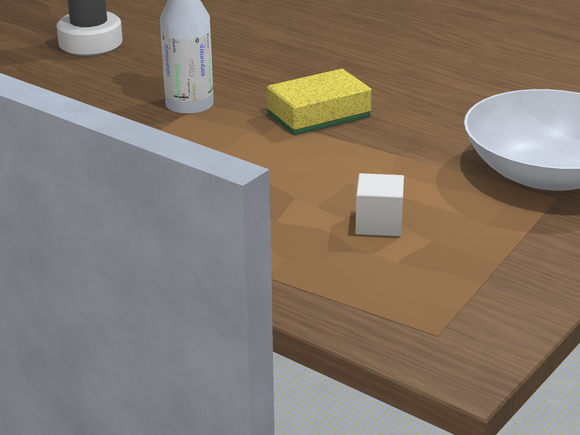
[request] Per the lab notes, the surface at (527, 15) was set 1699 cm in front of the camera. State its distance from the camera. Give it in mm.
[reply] About 1699 mm, going by the photo. Is 1699 cm a typo?
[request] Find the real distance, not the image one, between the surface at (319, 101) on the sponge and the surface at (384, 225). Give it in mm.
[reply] They're about 246 mm apart.
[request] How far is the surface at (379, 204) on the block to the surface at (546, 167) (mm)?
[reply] About 175 mm apart.
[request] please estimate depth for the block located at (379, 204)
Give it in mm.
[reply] Its depth is about 1168 mm.
